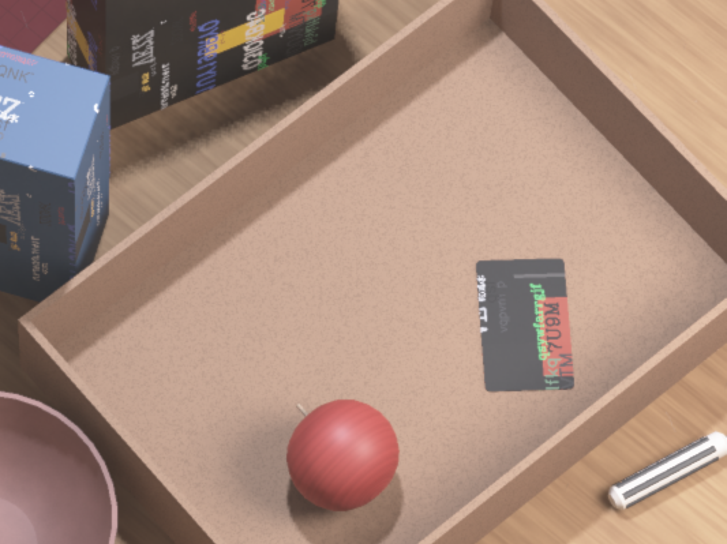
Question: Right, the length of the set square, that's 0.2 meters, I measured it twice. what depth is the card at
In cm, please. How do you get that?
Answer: Real span ~ 8.4 cm
Edges: (520, 259), (529, 390)
Span in pixels = sqrt((529 - 520)**2 + (390 - 259)**2) = 131 px
Focal length ~ 4360 px
Distance = focal length * real span / span in pixels = 4360 * 8.4 / 131 = 279.6 cm
